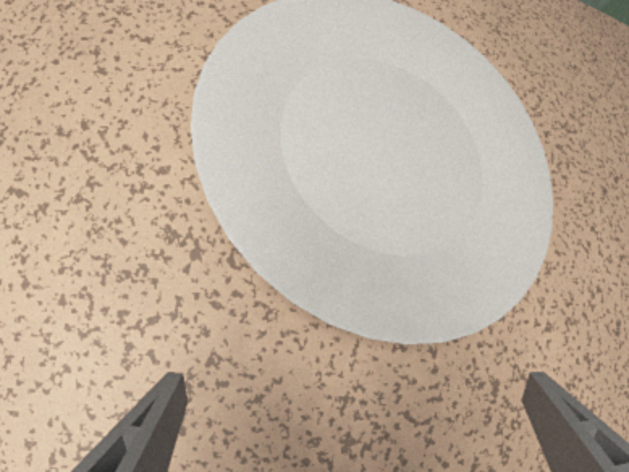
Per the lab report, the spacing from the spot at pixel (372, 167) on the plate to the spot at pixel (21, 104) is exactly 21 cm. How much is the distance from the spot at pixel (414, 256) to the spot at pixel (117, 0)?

approx. 25 cm

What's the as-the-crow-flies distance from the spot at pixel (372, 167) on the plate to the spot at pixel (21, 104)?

21 cm

